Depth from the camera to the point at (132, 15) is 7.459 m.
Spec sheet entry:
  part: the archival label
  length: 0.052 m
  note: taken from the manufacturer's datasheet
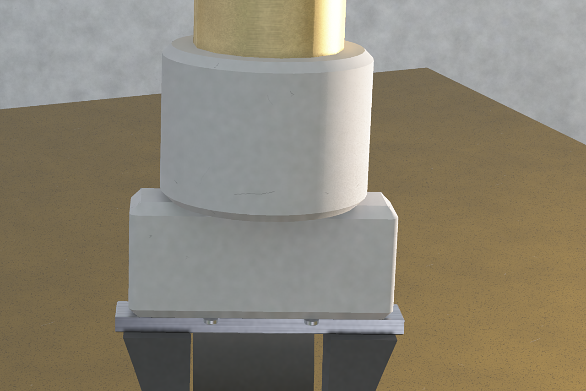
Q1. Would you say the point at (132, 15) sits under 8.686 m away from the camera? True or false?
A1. True

